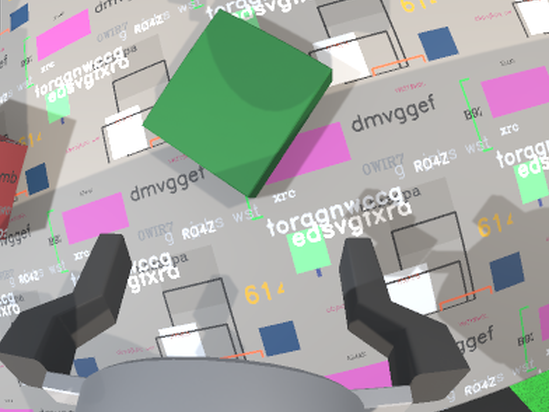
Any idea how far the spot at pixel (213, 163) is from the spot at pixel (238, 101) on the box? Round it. 4 centimetres.
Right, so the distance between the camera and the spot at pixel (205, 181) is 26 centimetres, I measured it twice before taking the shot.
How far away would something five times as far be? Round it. 130 centimetres.
